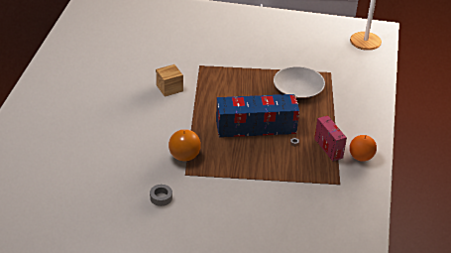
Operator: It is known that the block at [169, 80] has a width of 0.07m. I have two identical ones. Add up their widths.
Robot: 0.14m
